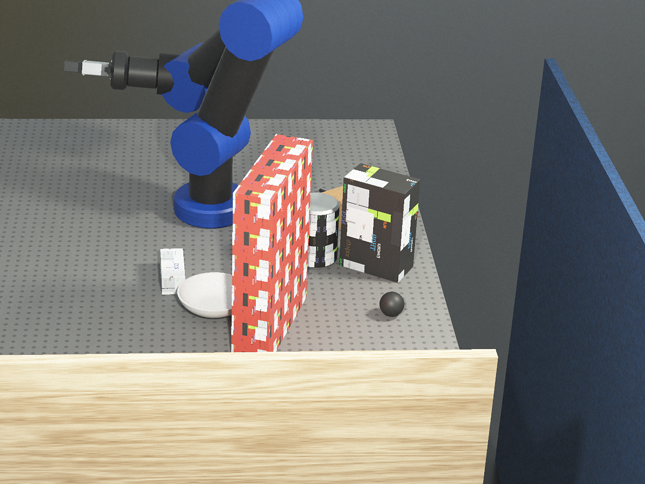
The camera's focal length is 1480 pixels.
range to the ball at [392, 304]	233 centimetres
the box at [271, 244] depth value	212 centimetres
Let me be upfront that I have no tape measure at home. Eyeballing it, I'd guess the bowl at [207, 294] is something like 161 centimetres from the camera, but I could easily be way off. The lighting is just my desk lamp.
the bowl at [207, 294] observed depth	238 centimetres
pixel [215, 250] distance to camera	251 centimetres
